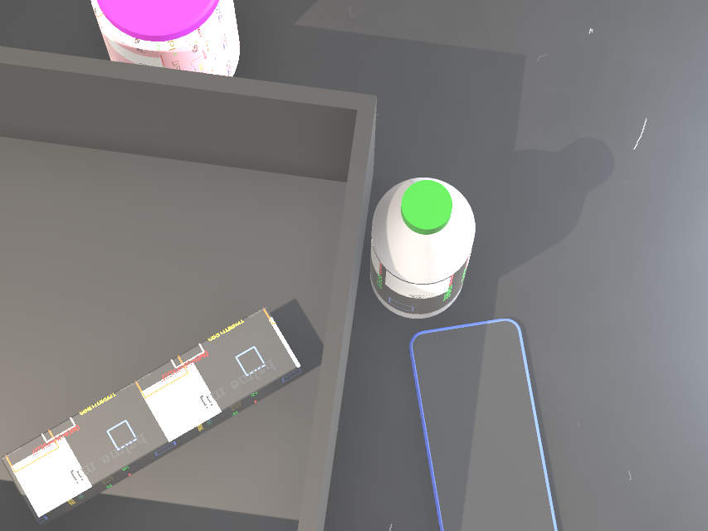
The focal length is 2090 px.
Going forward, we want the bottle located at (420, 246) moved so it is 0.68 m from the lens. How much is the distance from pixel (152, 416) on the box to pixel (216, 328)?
0.08 m
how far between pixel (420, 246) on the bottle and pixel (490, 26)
0.25 m
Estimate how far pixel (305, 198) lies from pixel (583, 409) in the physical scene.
0.23 m
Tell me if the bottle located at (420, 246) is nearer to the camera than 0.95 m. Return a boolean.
false
